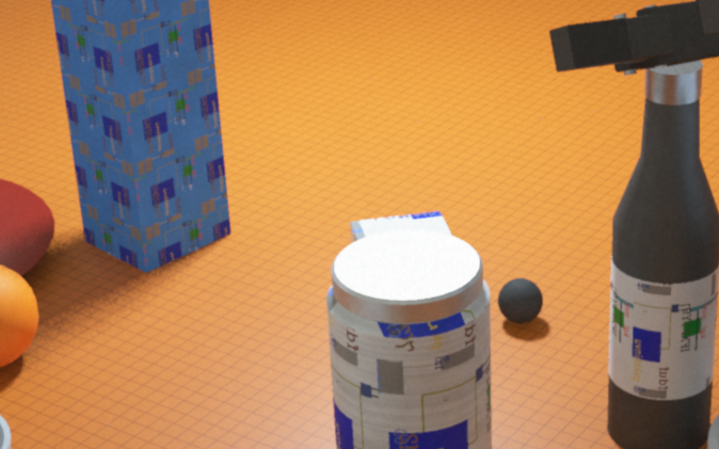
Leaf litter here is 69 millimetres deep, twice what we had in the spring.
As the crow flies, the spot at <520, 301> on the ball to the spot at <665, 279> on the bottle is 188 millimetres.
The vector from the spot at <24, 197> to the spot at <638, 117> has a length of 507 millimetres.
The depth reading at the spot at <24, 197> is 1253 millimetres.
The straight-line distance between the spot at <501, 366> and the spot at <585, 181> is 275 millimetres.
